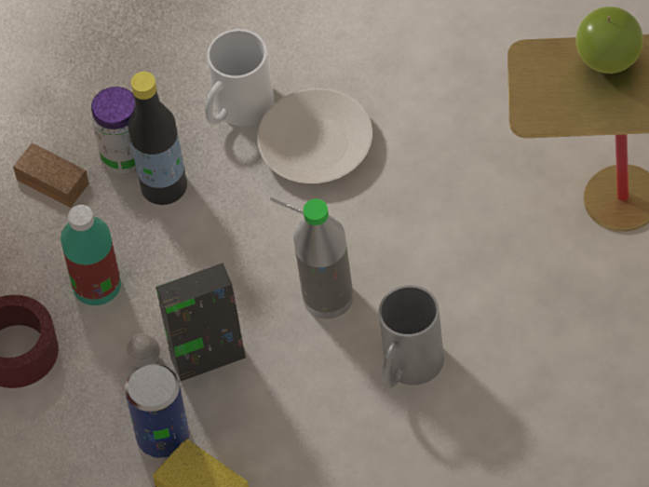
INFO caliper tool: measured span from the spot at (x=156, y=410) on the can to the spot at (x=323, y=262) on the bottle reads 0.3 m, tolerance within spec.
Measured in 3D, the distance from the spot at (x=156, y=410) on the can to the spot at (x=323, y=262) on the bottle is 0.3 m.
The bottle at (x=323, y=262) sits 5.32 m from the camera.
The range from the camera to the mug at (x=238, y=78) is 5.52 m.
